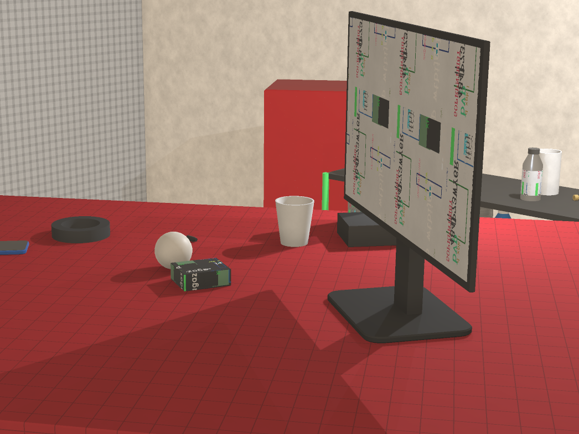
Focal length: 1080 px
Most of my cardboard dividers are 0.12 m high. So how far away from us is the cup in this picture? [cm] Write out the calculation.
Physical size ≈ 6.1 cm
Endpoints: (278, 221), (310, 221)
Size in pixels = 310 − 278 = 32 px
Distance from the camera = focal length × physical size ÷ size in pixels = 1080 × 6.1 ÷ 32 = 205.9 cm
